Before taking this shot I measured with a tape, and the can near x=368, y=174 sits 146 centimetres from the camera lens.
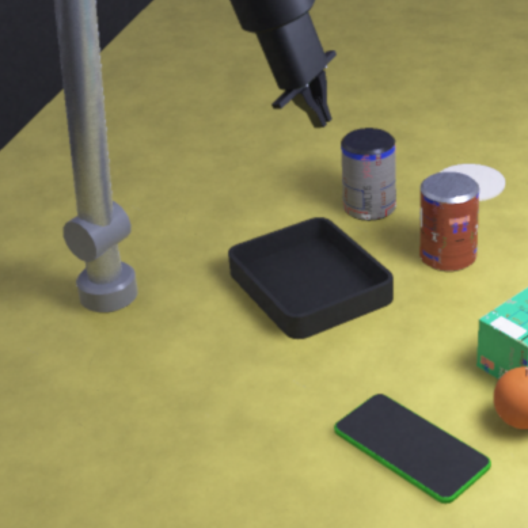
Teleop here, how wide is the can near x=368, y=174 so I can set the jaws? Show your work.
Depth = 146.0 cm, as given
Edges: (342, 174), (395, 174)
Apparent size = 395 - 342 = 53 px
Focal length ~ 1080 px
Physical size = depth * apparent size / focal length = 146.0 * 53 / 1080 = 7.2 cm
